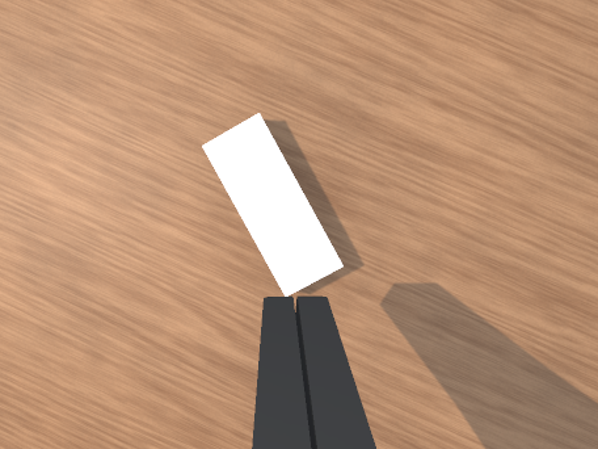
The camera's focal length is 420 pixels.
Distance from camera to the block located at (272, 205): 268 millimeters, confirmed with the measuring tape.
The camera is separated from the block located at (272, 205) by 268 millimeters.
